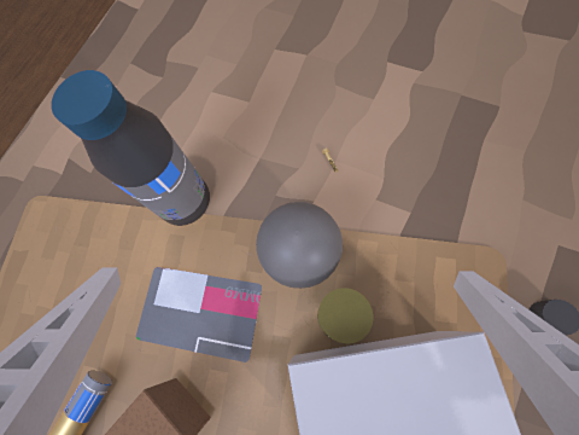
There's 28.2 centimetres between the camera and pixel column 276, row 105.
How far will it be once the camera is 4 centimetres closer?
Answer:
24.2 centimetres.
